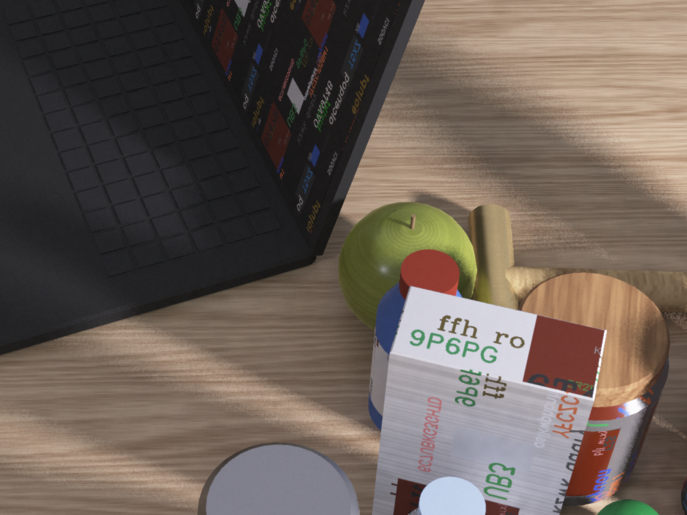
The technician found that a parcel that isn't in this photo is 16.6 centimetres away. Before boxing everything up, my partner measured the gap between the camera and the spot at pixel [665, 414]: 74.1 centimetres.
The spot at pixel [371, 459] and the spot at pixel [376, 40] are 20.7 centimetres apart.
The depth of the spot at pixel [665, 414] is 74.1 centimetres.
